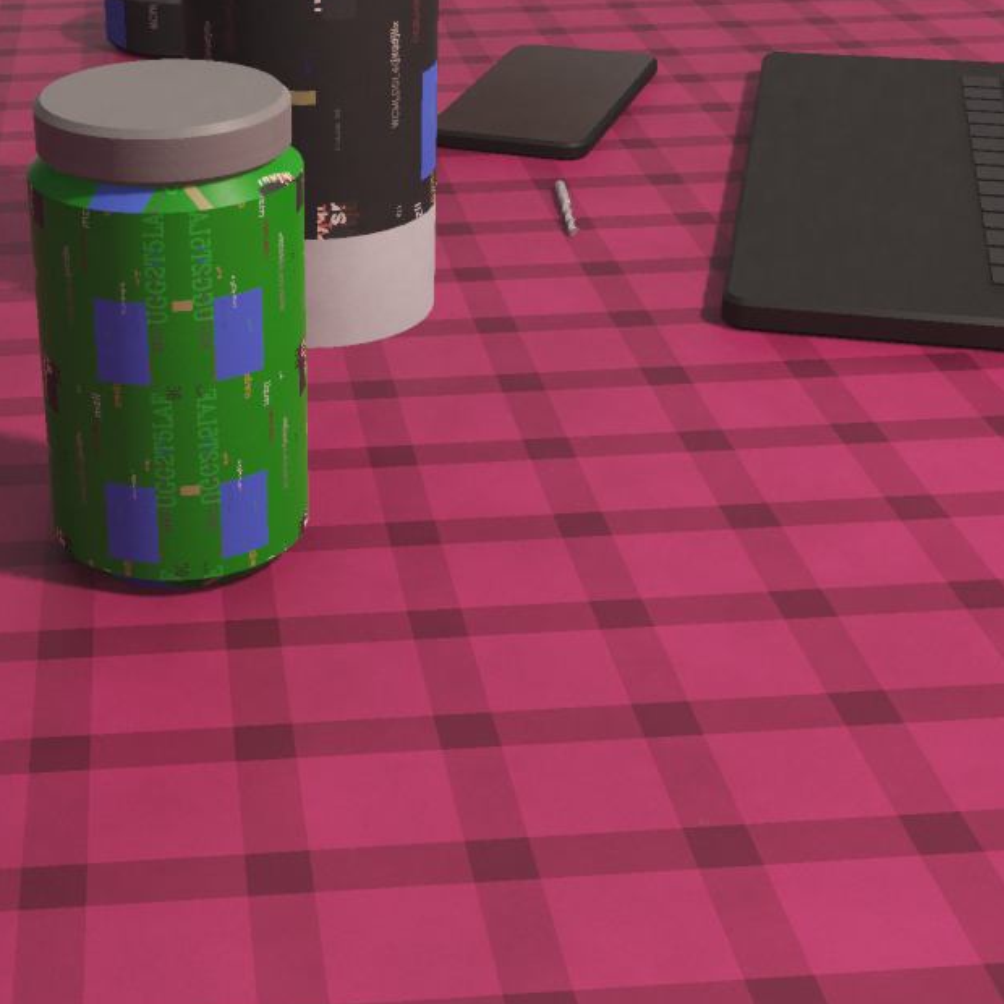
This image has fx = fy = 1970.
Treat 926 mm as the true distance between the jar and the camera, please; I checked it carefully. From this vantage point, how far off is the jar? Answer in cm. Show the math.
Depth = 92.6 cm (given)
So the depth is 92.6 cm.
